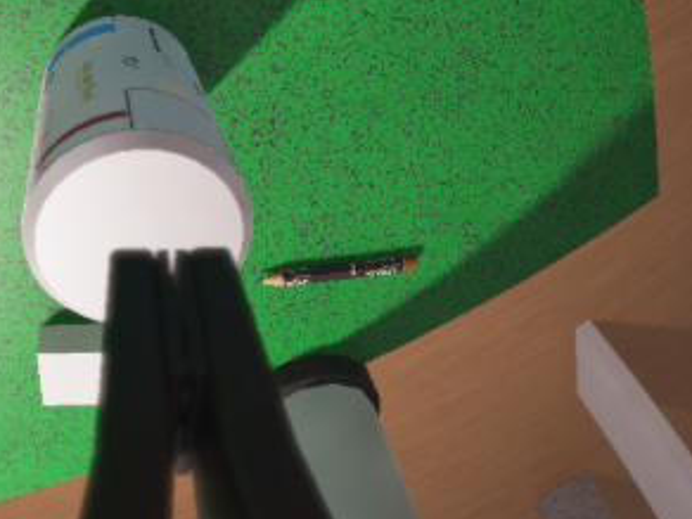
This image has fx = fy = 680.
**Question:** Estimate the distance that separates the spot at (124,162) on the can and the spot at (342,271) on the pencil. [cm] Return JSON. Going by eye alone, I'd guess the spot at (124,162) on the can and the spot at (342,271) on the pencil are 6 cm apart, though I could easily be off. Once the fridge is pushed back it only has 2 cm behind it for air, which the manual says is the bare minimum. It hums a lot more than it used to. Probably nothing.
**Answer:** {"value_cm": 21}

